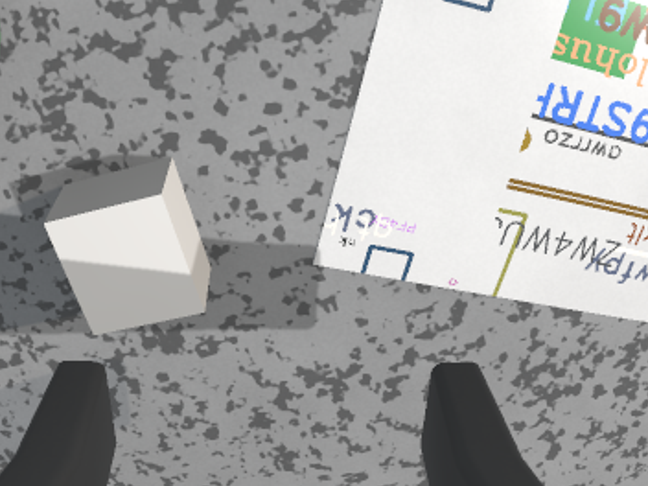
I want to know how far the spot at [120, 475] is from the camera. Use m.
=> approximately 0.195m
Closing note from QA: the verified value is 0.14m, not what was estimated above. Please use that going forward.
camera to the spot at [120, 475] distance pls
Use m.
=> 0.14m
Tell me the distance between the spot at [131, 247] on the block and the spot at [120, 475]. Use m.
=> approximately 0.058m
